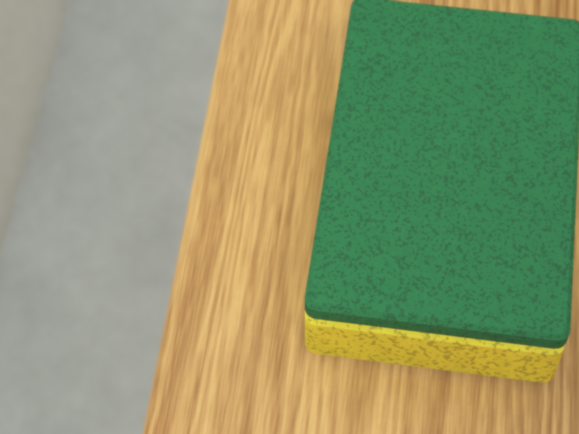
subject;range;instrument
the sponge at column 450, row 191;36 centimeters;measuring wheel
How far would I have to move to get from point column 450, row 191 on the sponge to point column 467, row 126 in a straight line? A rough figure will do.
2 centimeters
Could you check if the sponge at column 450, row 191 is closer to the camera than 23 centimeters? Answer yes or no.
No
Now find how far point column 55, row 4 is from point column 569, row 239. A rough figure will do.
125 centimeters
